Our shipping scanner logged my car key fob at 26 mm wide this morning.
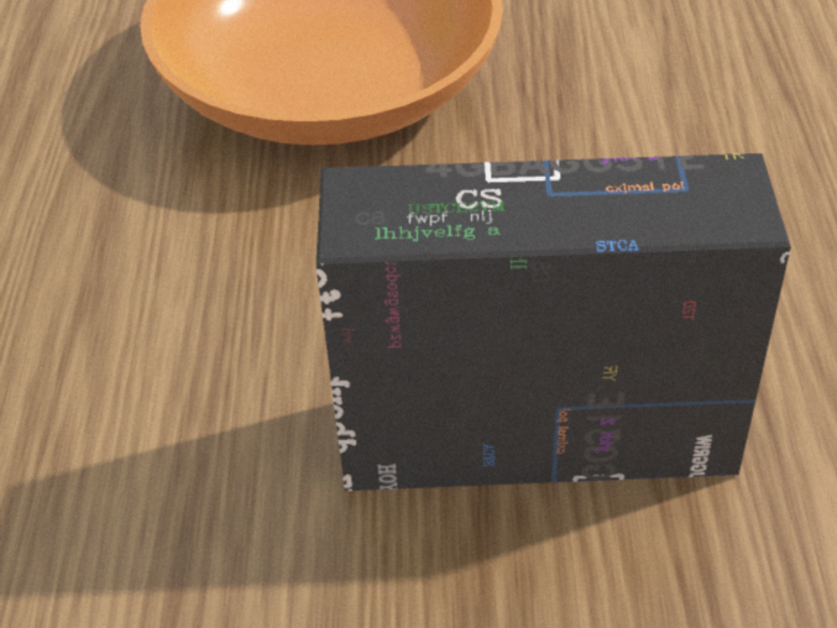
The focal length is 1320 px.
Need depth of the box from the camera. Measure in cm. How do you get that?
Real span ≈ 9.0 cm
Endpoints: (324, 329), (774, 314)
Span in the image = √((774 - 324)² + (329 - 314)²) = 450 px
Distance from the camera = focal length · real span / span in the image = 1320 · 9.0 / 450 = 26.4 cm
